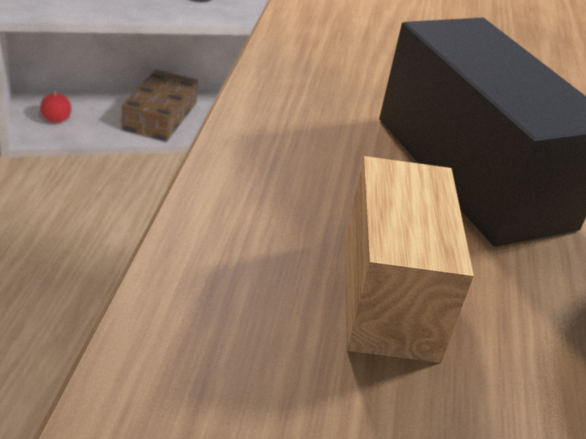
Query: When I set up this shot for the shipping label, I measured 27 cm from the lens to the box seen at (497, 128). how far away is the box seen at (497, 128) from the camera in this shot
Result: 27 cm
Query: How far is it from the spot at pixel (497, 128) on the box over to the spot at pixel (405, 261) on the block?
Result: 8 cm
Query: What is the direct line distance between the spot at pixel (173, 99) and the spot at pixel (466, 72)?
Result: 138 cm
